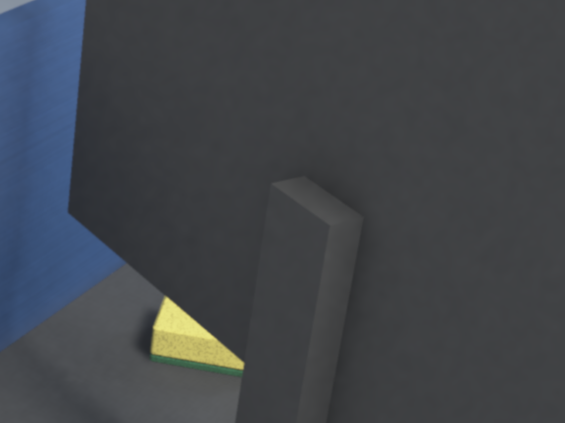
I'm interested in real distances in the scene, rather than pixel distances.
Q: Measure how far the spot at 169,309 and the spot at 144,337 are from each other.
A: Approximately 37 mm.
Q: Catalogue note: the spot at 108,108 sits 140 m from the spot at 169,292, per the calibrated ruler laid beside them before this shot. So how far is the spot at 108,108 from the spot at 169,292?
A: 140 m can't be right. It looks like about 135 mm.
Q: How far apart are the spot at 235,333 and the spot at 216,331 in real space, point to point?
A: Approximately 23 mm.
